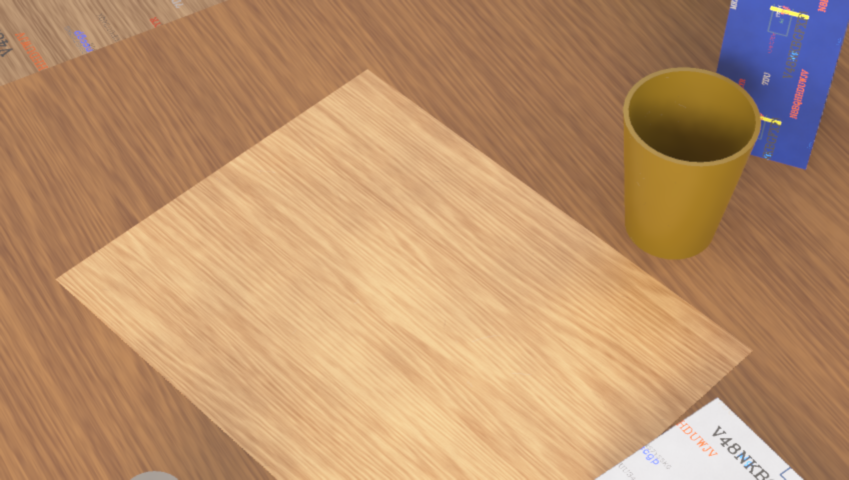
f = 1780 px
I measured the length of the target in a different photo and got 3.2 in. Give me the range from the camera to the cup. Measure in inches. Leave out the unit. 43.1
